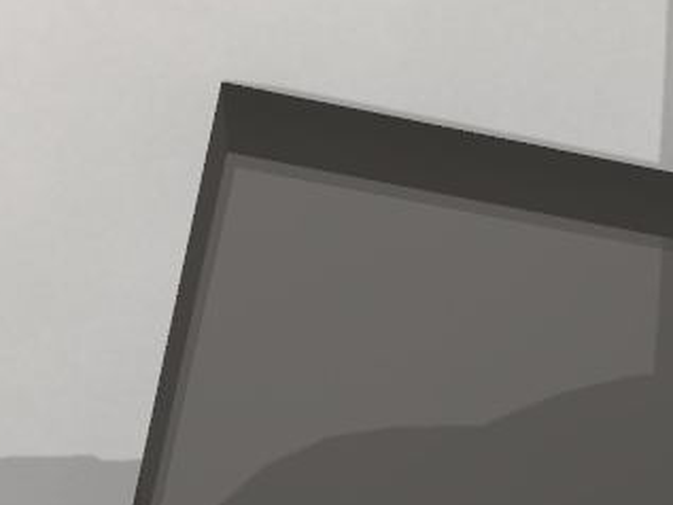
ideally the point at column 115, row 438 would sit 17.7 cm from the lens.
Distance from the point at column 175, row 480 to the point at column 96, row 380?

2.4 cm

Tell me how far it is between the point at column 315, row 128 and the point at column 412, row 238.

Roughly 1.5 cm.

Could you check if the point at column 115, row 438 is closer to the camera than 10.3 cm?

No

